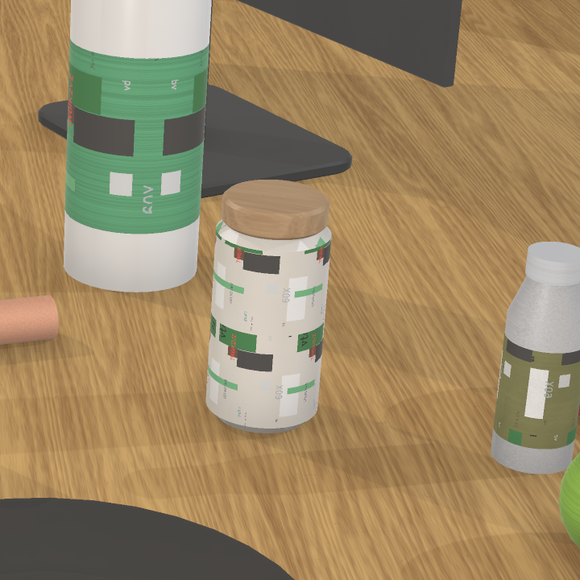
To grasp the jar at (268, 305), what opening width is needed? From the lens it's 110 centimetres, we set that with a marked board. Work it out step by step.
Depth ≈ 110.0 cm (as stated)
Edges: (212, 302), (325, 310)
Span in the image = √((325 − 212)² + (310 − 302)²) = 113 px
Focal length ≈ 2070 px
Real span = depth × span in the image ÷ focal length = 110.0 × 113 ÷ 2070 = 6.0 cm
